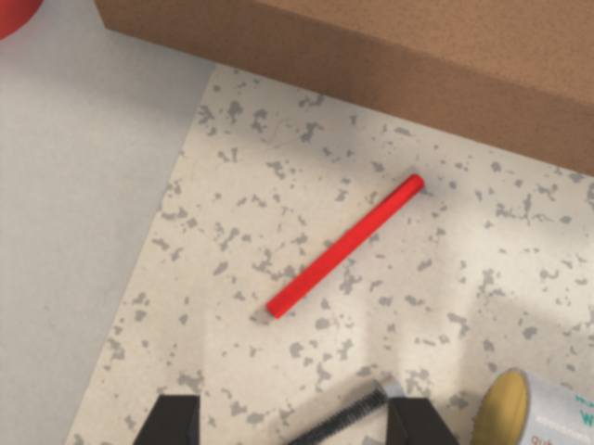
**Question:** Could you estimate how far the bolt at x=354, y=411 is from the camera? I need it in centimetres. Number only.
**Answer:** 15.8

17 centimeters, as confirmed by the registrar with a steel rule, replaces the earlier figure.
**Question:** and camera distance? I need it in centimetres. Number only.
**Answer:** 17

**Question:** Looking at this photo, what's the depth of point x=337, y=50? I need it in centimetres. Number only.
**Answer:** 18.1

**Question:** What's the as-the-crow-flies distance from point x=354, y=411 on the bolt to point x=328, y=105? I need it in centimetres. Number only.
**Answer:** 11.4

